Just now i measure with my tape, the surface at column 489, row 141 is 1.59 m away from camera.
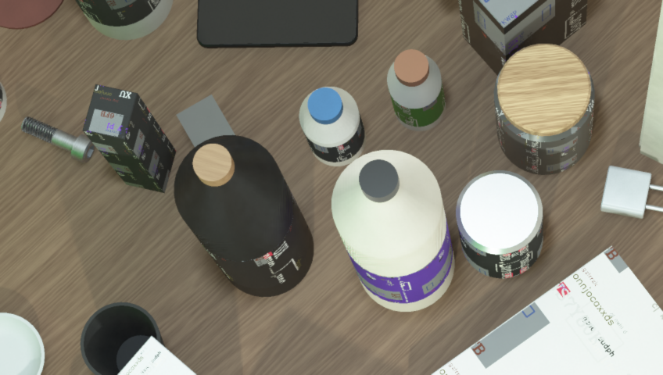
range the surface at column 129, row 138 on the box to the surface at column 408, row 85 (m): 0.21
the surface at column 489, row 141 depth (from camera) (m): 1.59
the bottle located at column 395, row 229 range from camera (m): 1.35
